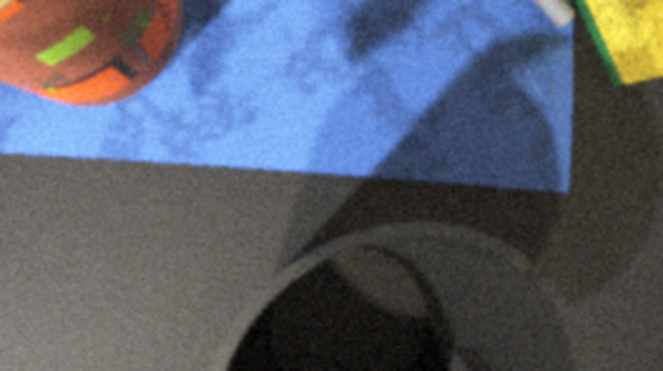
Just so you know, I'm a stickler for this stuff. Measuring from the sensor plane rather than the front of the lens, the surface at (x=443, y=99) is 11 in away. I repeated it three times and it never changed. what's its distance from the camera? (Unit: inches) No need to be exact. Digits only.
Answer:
11
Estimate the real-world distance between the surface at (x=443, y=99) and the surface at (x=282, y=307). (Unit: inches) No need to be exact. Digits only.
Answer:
5
